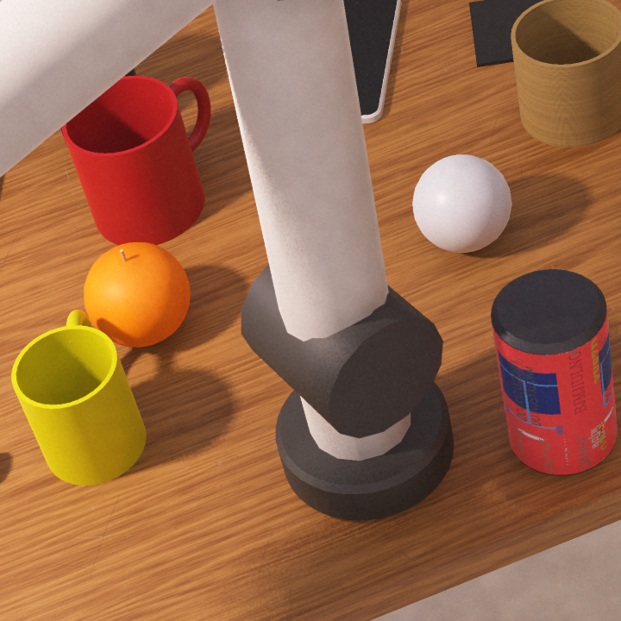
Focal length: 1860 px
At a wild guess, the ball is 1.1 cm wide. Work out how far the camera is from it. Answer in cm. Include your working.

Actual size ~ 6.5 cm
Endpoints: (418, 225), (506, 181)
Size in the image = sqrt((506 - 418)**2 + (225 - 181)**2) = 98 px
Depth = focal length * actual size / size in the image = 1860 * 6.5 / 98 = 123.4 cm
